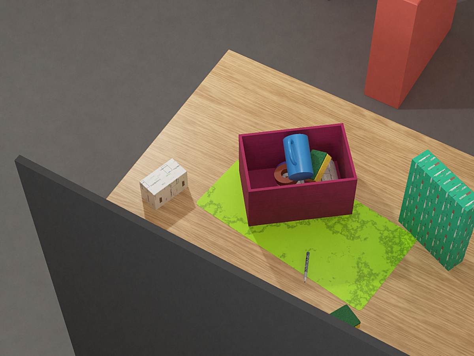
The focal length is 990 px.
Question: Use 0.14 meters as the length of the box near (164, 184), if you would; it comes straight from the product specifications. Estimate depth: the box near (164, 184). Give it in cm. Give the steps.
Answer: Actual size ≈ 14.0 cm (given)
Endpoints: (144, 198), (184, 168)
Apparent size = √((184 - 144)² + (198 - 168)²) = 50 px
Distance = focal length · actual size / apparent size = 990 · 14.0 / 50 = 277.2 cm
